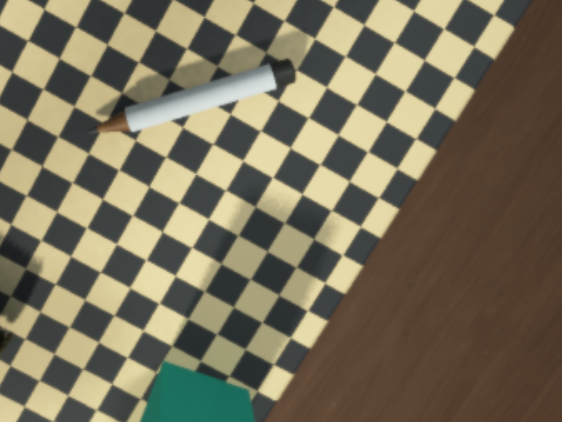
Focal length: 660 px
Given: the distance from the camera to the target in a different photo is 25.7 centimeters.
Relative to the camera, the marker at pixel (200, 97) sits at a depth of 27.8 centimeters.
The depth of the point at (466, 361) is 141.7 centimeters.
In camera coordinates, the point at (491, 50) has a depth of 30.3 centimeters.
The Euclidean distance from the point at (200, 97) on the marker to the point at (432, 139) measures 10.7 centimeters.
